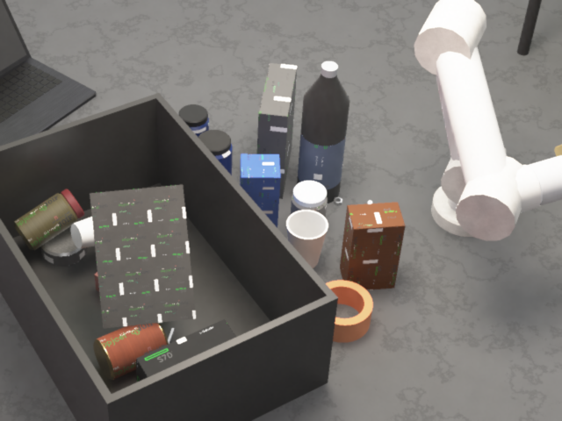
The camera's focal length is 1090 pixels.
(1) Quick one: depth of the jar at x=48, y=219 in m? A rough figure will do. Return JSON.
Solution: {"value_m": 2}
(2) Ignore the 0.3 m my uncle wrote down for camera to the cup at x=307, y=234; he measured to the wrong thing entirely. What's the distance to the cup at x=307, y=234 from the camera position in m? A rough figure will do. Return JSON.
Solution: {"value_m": 2.1}
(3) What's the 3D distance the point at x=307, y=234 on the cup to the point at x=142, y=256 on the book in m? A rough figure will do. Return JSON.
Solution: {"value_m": 0.4}
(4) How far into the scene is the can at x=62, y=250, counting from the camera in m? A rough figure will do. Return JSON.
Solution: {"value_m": 2}
